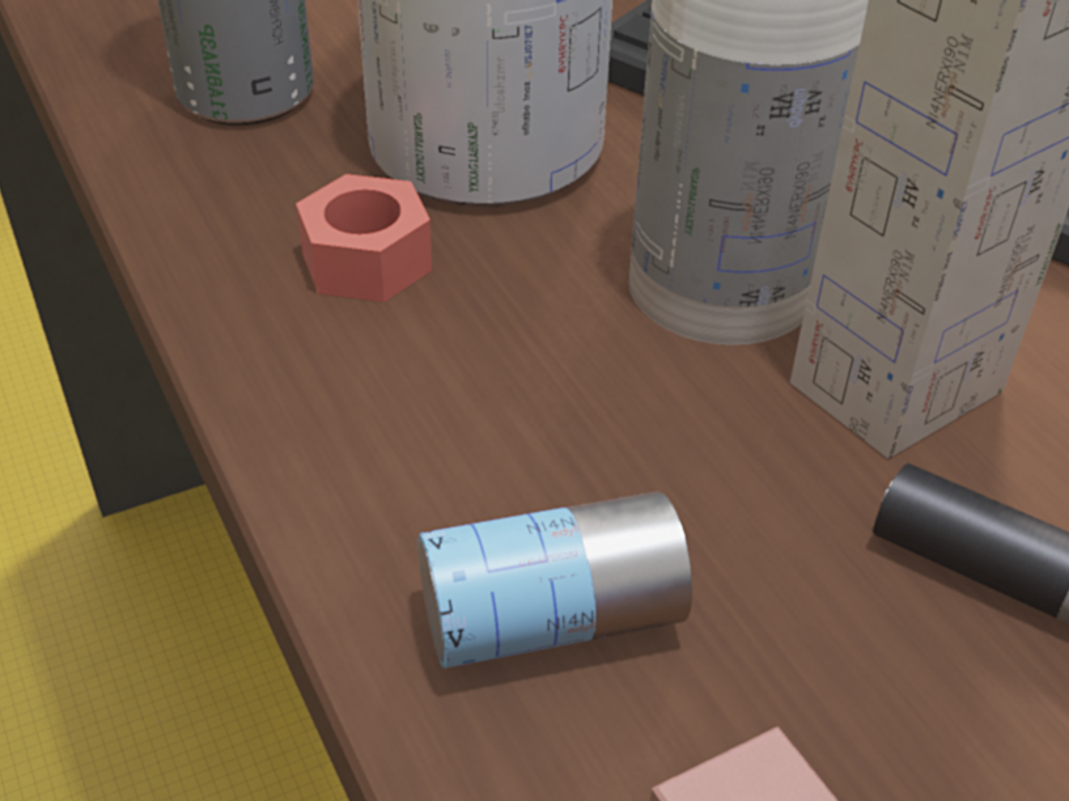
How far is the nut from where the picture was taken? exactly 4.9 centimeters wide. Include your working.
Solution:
Real size = 4.9 cm (as stated)
Edge pixels: (301, 241), (429, 235)
Apparent size = sqrt((429 - 301)**2 + (241 - 235)**2) = 128 px
Focal length ~ 1360 px
Depth = focal length * real size / apparent size = 1360 * 4.9 / 128 = 52.1 cm
